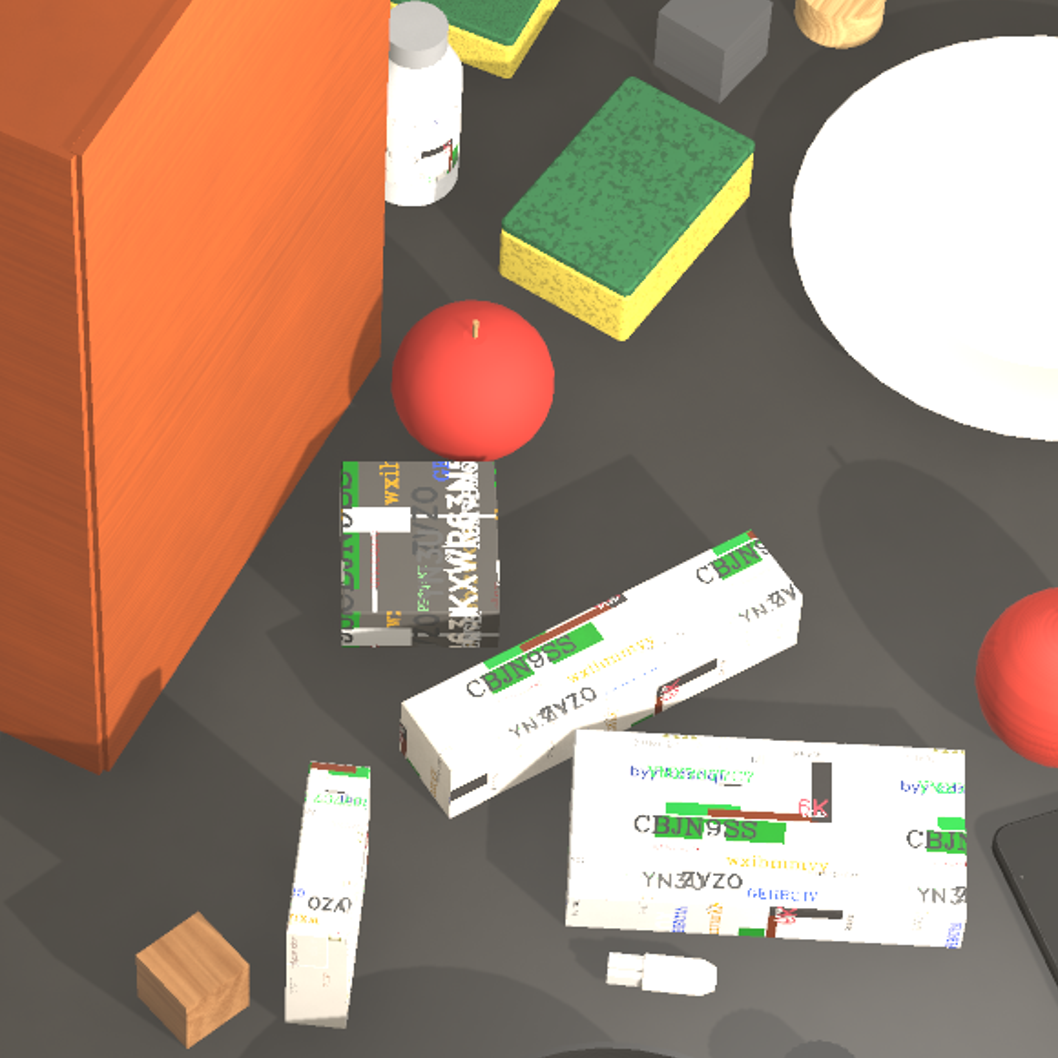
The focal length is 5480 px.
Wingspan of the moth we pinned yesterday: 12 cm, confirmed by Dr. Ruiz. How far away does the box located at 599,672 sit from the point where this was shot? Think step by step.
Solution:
Actual size ≈ 18.8 cm
Opposite edges: (413, 766), (788, 578)
Size in pixels = sqrt((788 - 413)^2 + (766 - 578)^2) = 419 px
Depth = focal length * actual size / size in pixels = 5480 * 18.8 / 419 = 245.9 cm
